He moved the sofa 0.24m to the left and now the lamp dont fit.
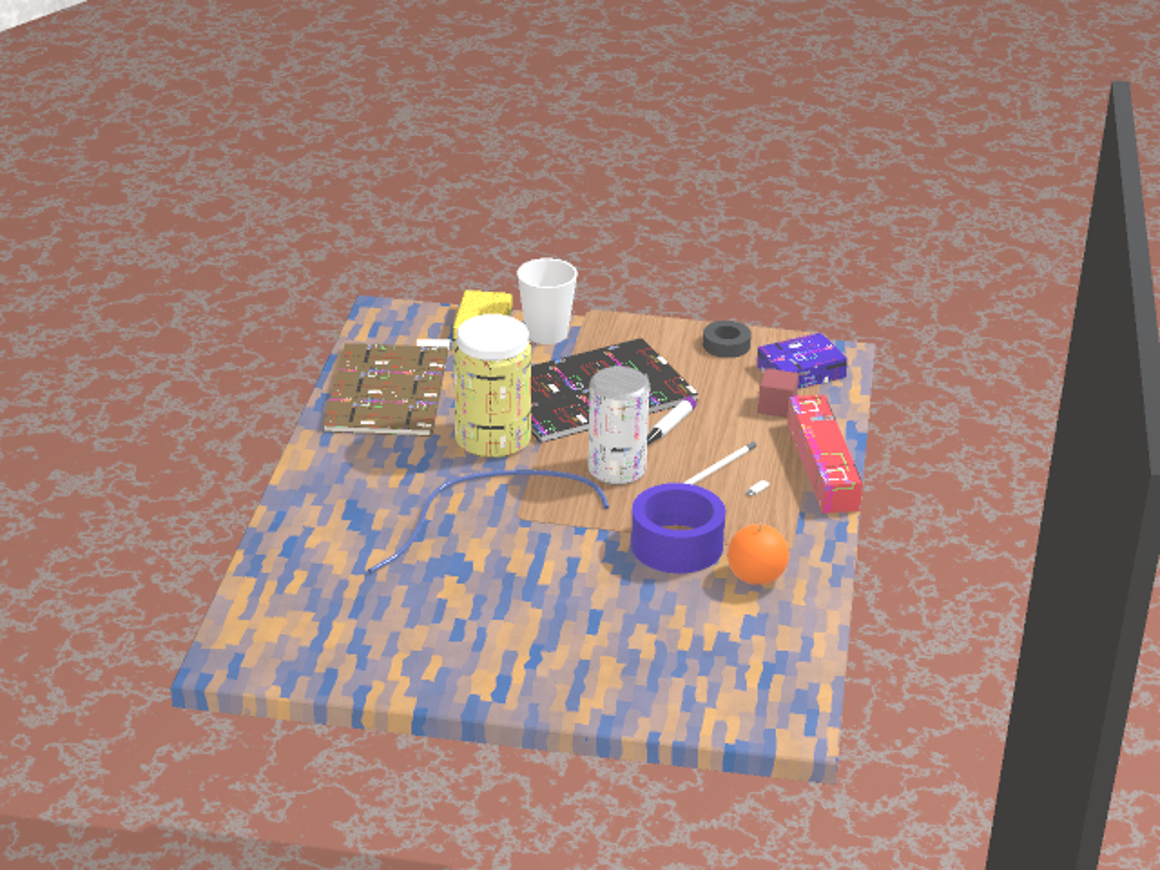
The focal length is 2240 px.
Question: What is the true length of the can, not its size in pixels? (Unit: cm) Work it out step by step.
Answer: Depth ~ 251.9 cm
Edges: (618, 367), (618, 484)
Apparent span = 484 - 367 = 117 px
Physical span = depth * apparent span / focal length = 251.9 * 117 / 2240 = 13.2 cm
